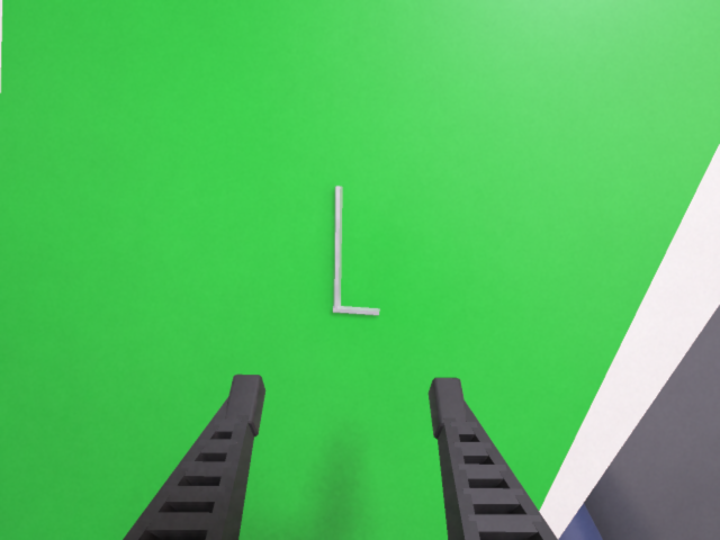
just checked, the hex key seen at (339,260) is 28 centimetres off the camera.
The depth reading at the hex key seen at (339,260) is 28 centimetres.
